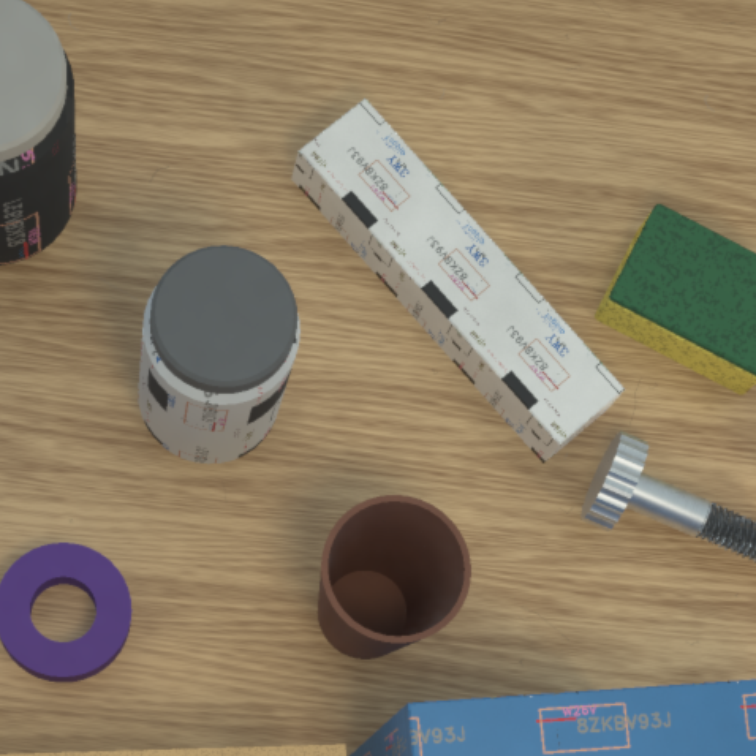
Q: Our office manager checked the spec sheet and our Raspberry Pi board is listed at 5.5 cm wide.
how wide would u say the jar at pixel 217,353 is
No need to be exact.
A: 7 cm
